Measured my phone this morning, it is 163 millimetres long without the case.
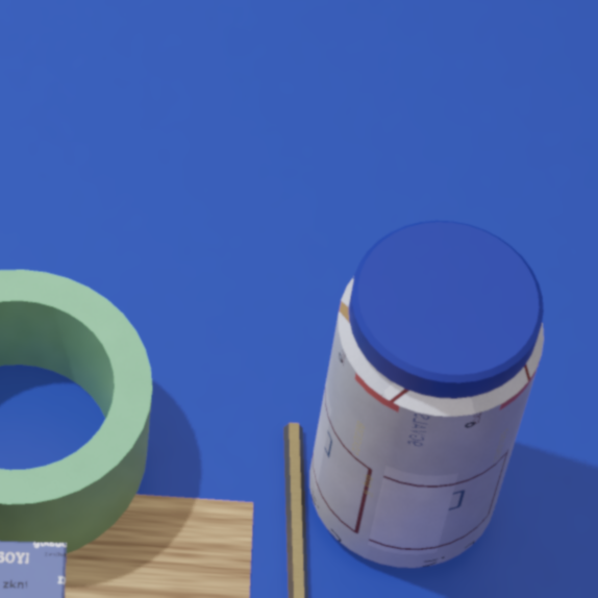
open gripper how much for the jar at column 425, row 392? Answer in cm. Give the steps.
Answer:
Distance from the camera ≈ 95.1 cm
Endpoints: (327, 374), (522, 413)
Size in pixels = √((522 − 327)² + (413 − 374)²) = 199 px
Focal length ≈ 2620 px
True size = distance from the camera × size in pixels ÷ focal length = 95.1 × 199 ÷ 2620 = 7.2 cm
